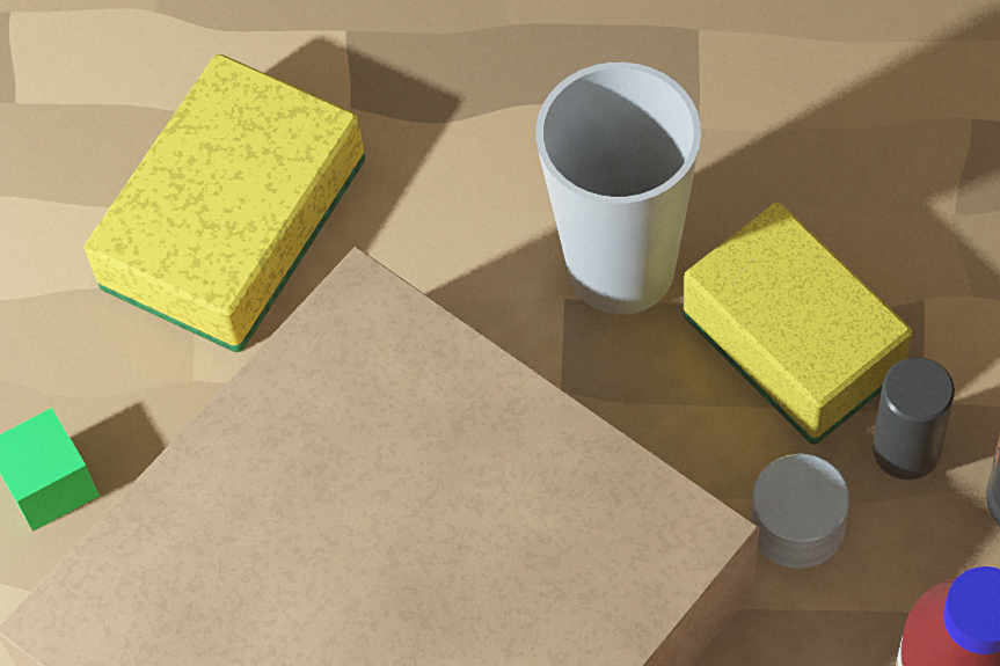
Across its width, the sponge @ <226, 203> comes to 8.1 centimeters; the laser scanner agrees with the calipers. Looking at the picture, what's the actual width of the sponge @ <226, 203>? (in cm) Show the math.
Actual size = 8.1 cm, as given
No estimate is needed, so the answer is 8.1 cm.
